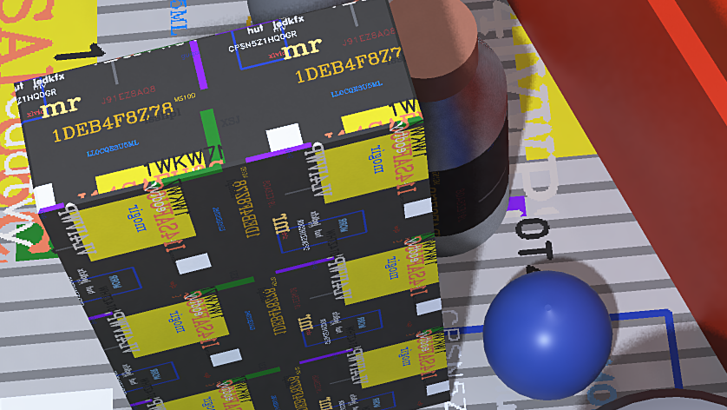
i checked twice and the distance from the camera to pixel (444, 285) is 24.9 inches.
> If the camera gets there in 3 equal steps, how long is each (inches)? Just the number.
8.3
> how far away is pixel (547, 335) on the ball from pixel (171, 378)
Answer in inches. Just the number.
4.4
